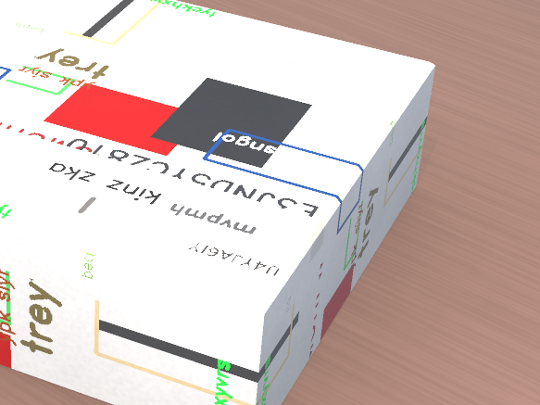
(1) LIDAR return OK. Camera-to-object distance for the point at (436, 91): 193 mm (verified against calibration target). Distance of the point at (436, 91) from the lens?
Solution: Along the camera's viewing axis, the point at (436, 91) is 193 mm out.
